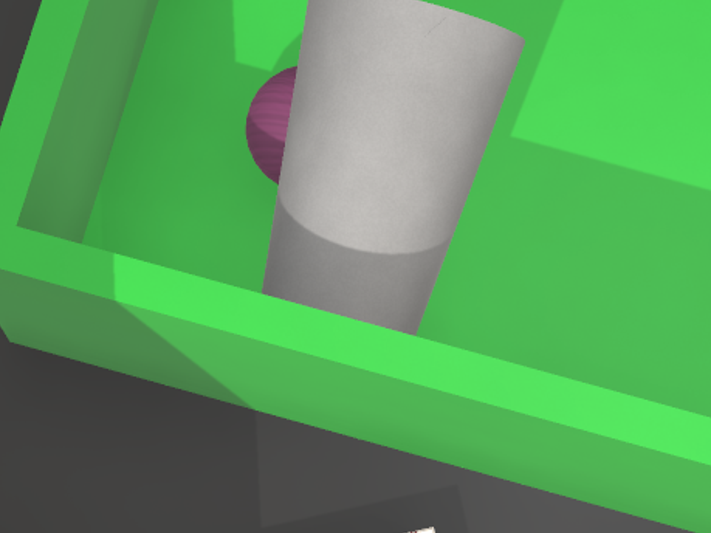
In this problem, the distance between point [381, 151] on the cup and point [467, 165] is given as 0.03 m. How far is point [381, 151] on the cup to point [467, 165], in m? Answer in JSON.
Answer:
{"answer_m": 0.03}
